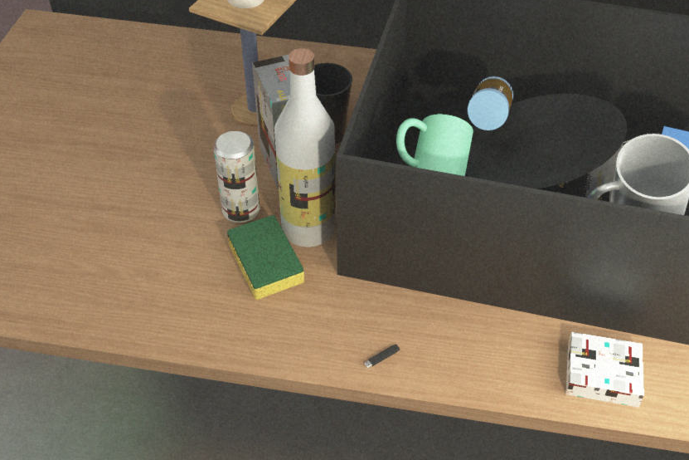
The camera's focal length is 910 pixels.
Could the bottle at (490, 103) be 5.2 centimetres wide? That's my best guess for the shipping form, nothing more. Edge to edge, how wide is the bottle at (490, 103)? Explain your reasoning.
Distance ≈ 119.3 cm
Endpoints: (472, 96), (509, 109)
Size in the image = √((509 - 472)² + (109 - 96)²) = 39 px
Real size = distance × size in the image / focal length = 119.3 × 39 / 910 = 5.1 cm
